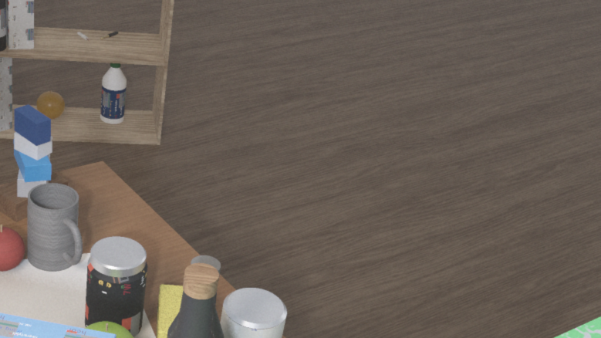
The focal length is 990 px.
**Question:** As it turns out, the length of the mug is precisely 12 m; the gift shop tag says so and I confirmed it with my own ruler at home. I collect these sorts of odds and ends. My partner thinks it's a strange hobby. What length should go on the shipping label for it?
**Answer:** About 12 cm, going by the photo. Is 12 m a typo?

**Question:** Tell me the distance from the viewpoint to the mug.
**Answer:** Roughly 128 cm.

